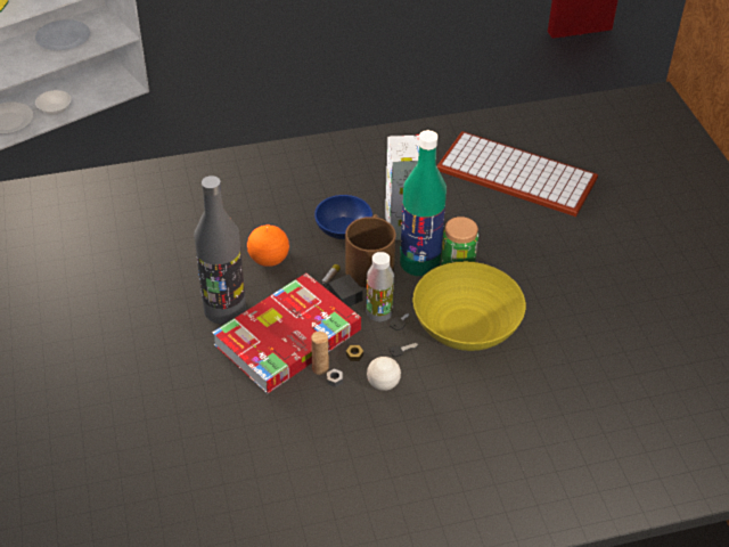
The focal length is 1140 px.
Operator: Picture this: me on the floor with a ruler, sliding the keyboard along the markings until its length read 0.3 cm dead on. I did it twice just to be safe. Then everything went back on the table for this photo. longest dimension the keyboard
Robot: It looks closer to 0.3 metres, so I'd double-check that 0.3 cm.
